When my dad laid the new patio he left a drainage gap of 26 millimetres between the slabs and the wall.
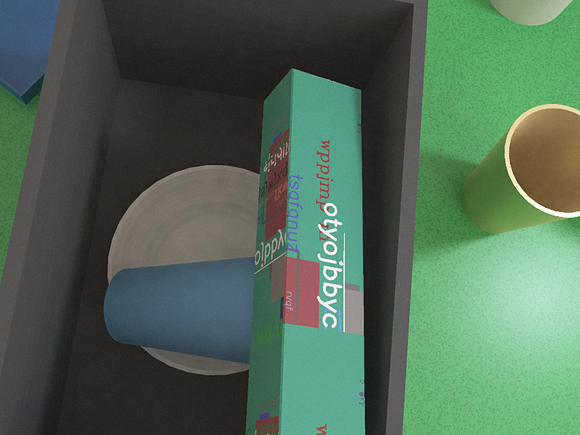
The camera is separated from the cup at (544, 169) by 519 millimetres.
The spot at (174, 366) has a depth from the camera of 452 millimetres.
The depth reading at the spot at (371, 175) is 438 millimetres.
